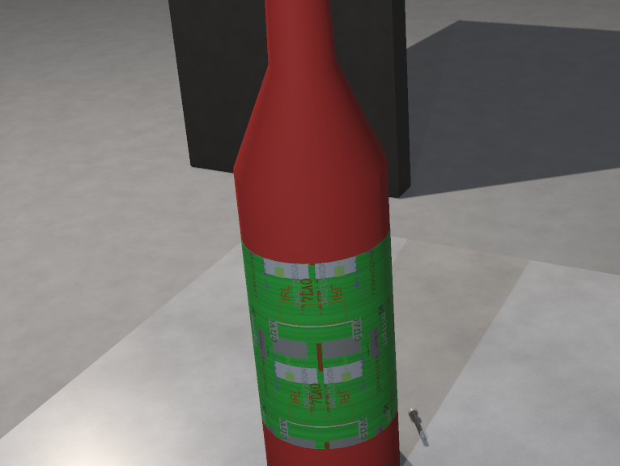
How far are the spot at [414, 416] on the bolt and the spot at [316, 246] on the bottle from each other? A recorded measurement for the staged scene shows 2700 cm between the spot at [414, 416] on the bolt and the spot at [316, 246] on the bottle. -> 2700 cm can't be right. It looks like about 17.7 cm.
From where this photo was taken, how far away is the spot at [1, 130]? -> roughly 293.6 cm
